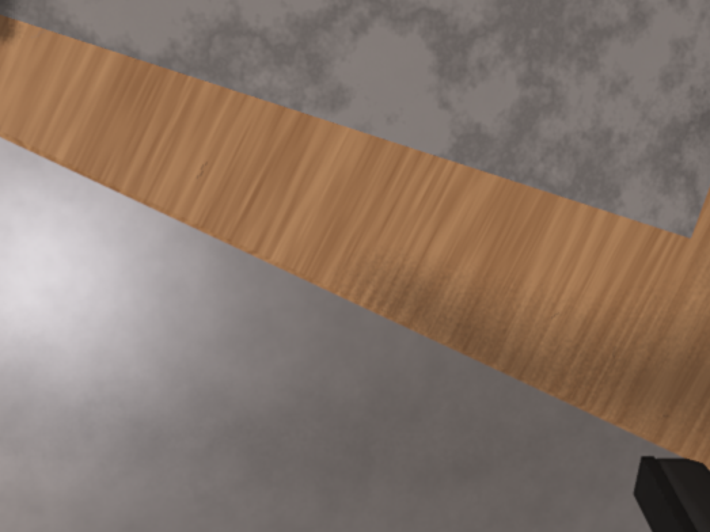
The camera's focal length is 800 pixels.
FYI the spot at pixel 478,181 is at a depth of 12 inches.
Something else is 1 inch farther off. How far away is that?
13 inches

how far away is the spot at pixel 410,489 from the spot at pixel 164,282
about 17 inches

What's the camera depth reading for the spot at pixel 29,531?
about 36 inches

